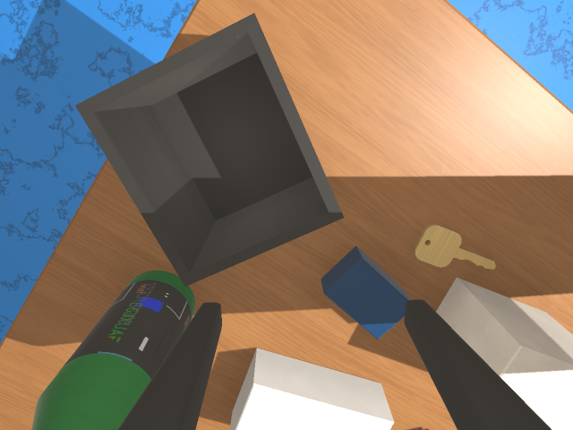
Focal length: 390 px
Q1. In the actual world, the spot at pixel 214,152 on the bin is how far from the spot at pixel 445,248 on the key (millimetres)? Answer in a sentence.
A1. That's roughly 169 mm.

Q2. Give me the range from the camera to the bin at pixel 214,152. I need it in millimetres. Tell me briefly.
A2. 245 mm.

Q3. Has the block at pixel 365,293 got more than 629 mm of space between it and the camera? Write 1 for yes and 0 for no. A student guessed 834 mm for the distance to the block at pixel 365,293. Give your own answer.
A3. 0

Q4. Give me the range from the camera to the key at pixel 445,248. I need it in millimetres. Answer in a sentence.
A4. The depth is 267 mm.

